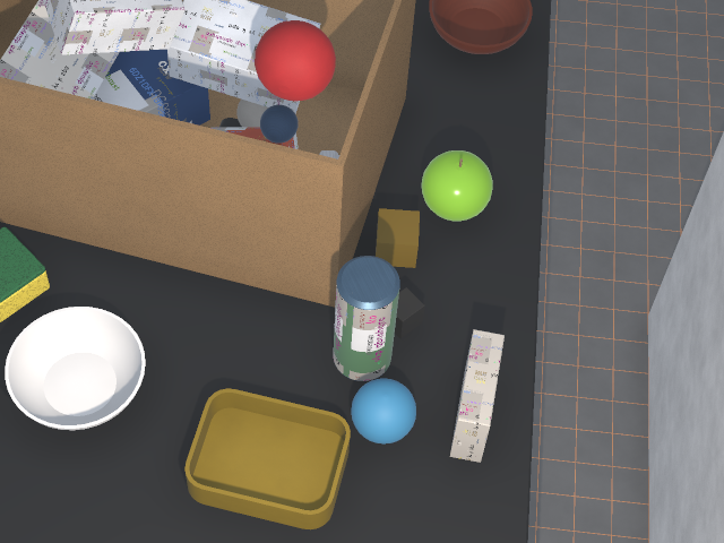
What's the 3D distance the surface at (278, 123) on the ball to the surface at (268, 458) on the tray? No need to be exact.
approximately 1 foot
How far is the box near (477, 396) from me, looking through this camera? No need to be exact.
approximately 4 feet
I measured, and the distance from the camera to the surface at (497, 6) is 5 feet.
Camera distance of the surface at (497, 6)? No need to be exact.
5 feet
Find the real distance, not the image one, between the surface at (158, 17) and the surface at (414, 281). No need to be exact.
approximately 1 foot
